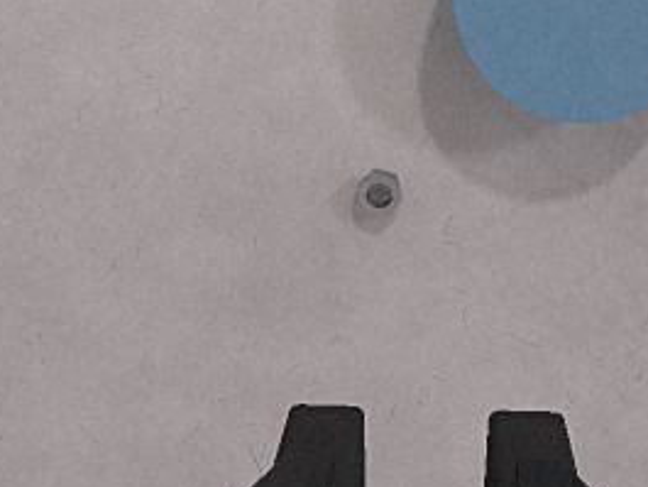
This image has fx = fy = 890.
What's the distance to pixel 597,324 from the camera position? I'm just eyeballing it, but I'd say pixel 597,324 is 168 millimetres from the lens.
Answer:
roughly 222 millimetres
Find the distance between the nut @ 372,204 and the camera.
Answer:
roughly 213 millimetres
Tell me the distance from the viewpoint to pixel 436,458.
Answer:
roughly 241 millimetres
